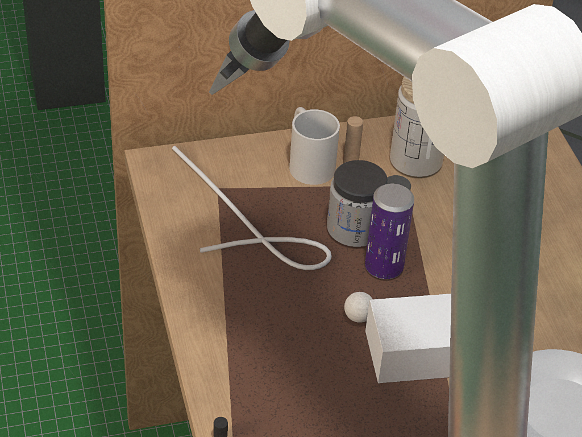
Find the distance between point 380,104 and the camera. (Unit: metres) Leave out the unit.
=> 2.09
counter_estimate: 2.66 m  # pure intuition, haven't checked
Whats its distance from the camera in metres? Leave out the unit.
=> 2.09
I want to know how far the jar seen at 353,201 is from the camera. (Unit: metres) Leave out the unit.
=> 1.78
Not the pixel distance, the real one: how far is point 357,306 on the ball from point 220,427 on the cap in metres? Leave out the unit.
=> 0.25
